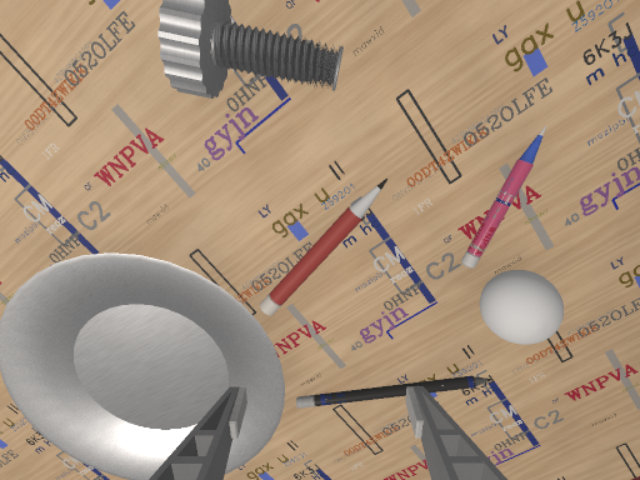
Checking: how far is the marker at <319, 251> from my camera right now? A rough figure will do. Approx. 8 inches
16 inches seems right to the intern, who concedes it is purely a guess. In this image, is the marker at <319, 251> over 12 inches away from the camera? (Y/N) N
